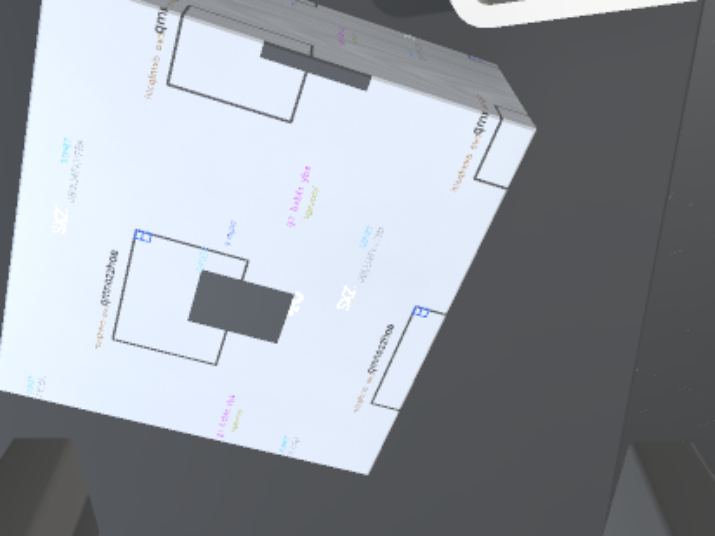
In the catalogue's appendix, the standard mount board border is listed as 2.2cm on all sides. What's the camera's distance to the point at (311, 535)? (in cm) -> Close to 45.4cm.
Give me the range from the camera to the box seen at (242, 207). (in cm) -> Looks like 25.7cm.
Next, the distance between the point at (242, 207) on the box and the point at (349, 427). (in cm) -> 10.8cm or so.
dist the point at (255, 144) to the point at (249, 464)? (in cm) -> About 23.3cm apart.
